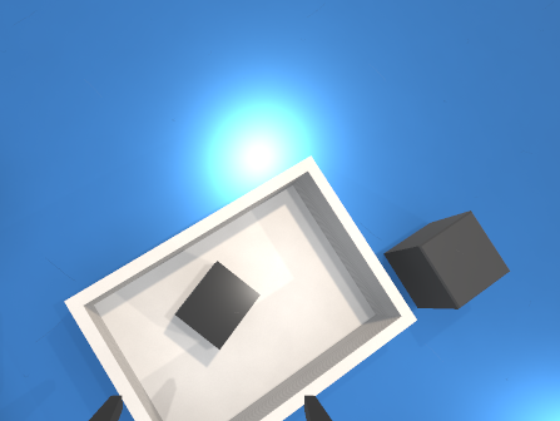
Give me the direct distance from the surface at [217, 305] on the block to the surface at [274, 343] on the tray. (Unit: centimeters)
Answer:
approximately 5 centimeters
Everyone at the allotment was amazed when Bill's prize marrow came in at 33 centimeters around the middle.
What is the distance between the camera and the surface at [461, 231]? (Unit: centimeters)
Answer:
approximately 27 centimeters
